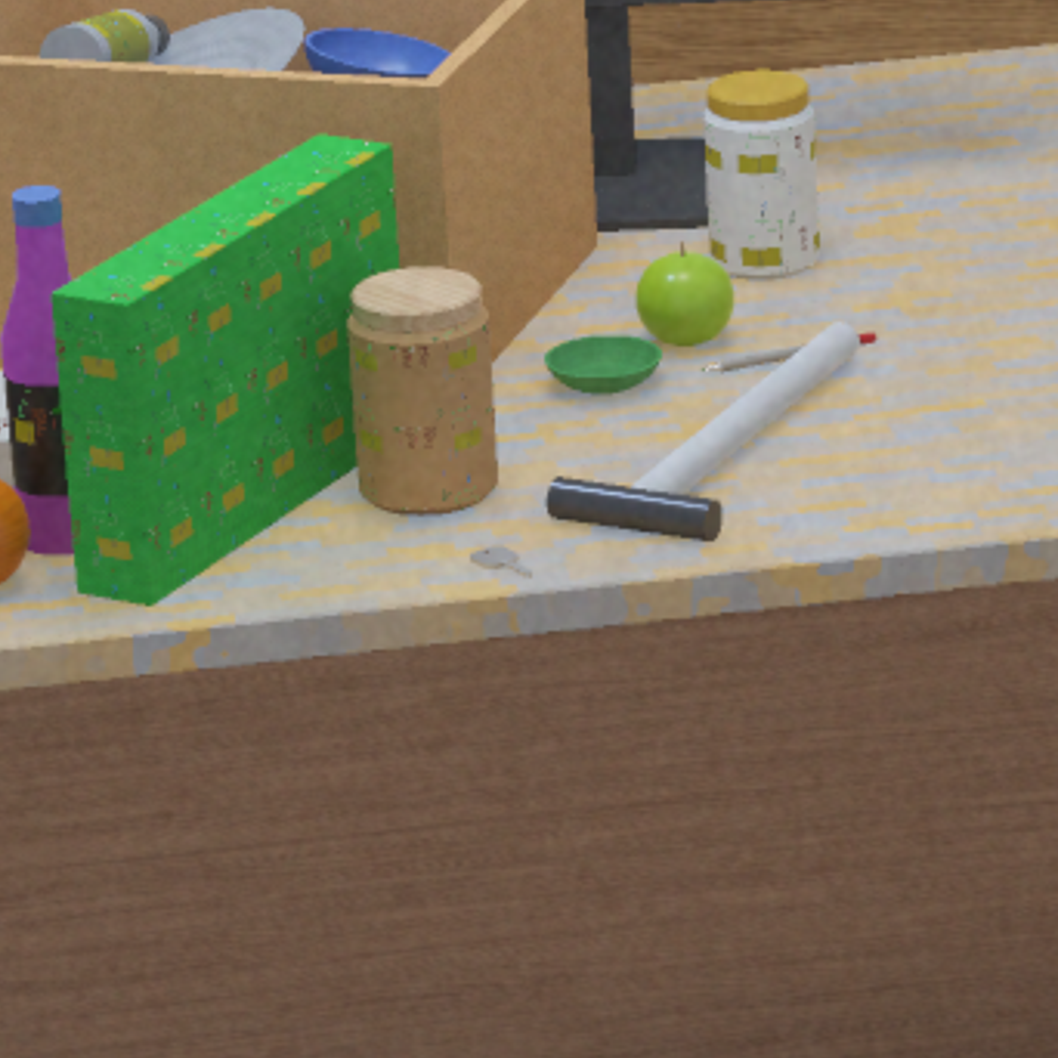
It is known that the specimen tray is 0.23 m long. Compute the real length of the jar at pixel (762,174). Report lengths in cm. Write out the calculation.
Distance from the camera ≈ 431.1 cm
Opposite edges: (756, 71), (766, 278)
Size in pixels = √((766 - 756)² + (278 - 71)²) = 207 px
Focal length ≈ 6280 px
Physical size = distance from the camera · size in pixels / focal length = 431.1 · 207 / 6280 = 14.2 cm
